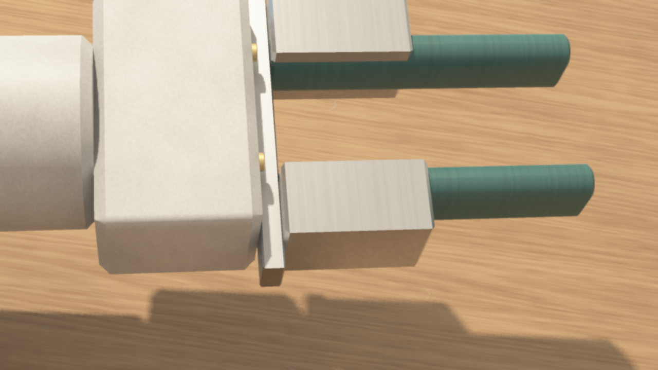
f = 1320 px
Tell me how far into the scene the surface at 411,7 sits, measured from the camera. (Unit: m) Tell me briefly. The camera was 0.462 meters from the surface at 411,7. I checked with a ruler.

0.462 meters.

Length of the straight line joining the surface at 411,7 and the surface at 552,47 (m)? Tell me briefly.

It comes to 0.174 meters.

